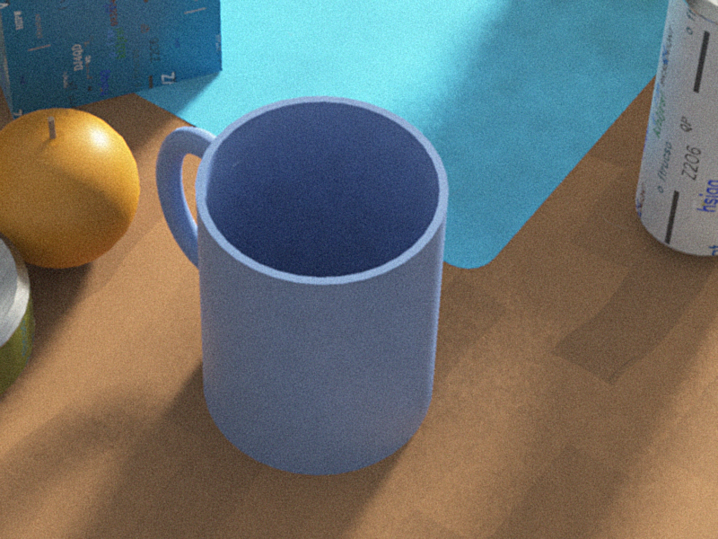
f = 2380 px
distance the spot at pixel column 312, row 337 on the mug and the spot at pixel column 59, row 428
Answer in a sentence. A string stretched from the spot at pixel column 312, row 337 on the mug to the spot at pixel column 59, row 428 would measure 13 cm.
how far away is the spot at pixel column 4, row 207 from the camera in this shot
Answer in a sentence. The range from the camera to the spot at pixel column 4, row 207 is 91 cm.
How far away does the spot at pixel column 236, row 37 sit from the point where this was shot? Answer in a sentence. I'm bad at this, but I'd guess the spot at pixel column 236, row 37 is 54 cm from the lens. The spot at pixel column 236, row 37 is at a depth of 103 cm.
